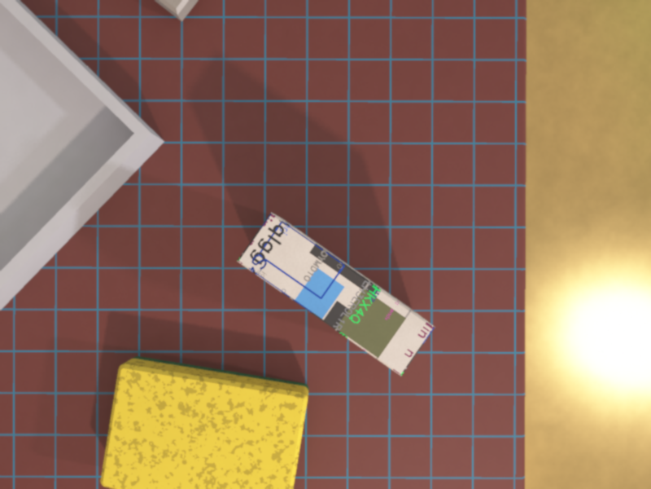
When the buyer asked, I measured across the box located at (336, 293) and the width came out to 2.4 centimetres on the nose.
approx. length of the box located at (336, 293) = 7.9 centimetres
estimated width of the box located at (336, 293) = 2.4 centimetres
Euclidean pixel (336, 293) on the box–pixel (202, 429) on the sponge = 10.1 centimetres
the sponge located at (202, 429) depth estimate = 28.3 centimetres
